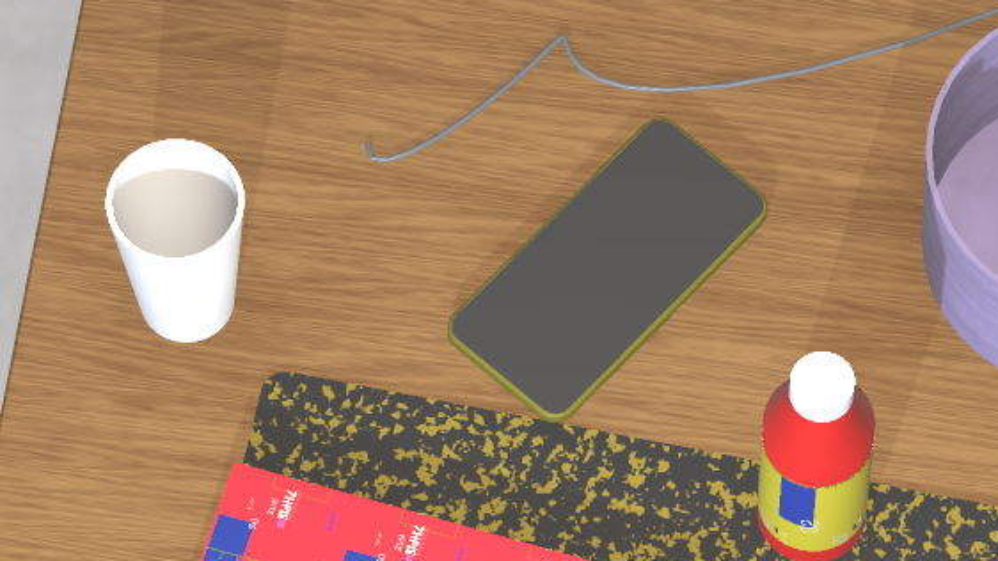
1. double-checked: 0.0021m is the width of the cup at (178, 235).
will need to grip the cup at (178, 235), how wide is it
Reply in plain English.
It looks closer to 0.06m, so I'd double-check that 0.0021m.
